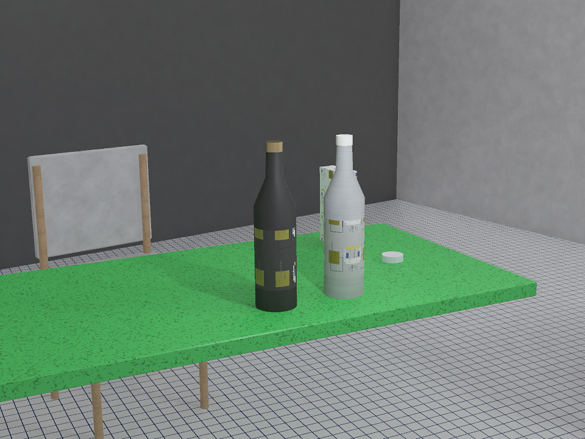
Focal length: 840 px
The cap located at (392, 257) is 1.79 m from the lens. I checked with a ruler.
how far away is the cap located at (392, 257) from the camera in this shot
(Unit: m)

1.79 m

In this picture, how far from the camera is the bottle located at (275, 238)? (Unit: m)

1.47 m

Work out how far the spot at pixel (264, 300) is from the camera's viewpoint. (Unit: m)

1.5 m

